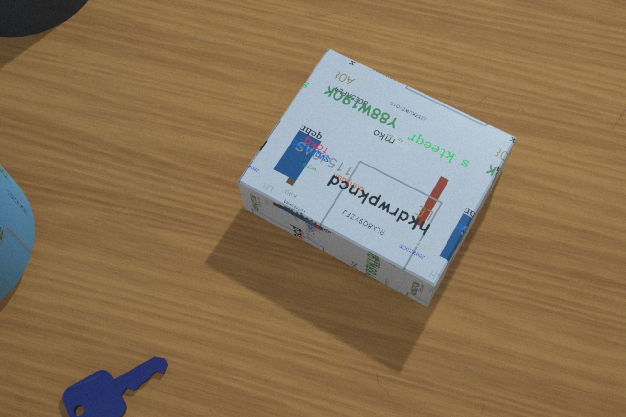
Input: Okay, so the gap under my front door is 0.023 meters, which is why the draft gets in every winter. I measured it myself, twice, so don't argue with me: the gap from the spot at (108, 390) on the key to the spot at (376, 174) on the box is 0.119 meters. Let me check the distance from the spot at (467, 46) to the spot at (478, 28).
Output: Roughly 0.01 meters
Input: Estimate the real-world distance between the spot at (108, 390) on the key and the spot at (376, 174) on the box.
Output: 0.119 meters
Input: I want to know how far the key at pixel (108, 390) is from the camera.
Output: Roughly 0.282 meters
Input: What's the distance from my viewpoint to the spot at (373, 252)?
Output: Roughly 0.276 meters
